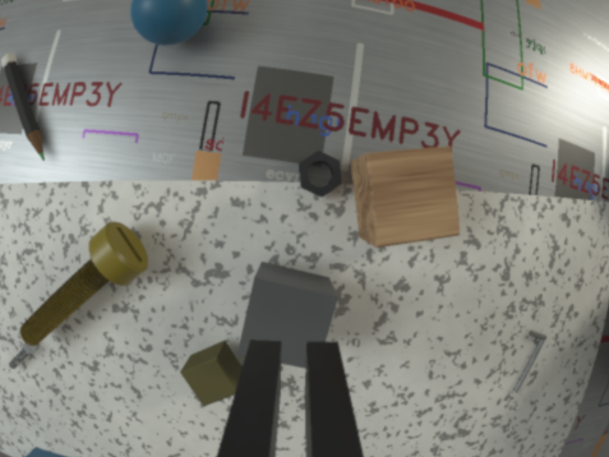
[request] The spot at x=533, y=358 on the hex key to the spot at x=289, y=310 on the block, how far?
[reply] The distance is about 172 mm.
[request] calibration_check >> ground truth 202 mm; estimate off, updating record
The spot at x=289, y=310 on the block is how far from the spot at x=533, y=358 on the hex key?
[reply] I get 202 mm.
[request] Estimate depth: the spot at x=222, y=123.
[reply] Depth: 194 mm.
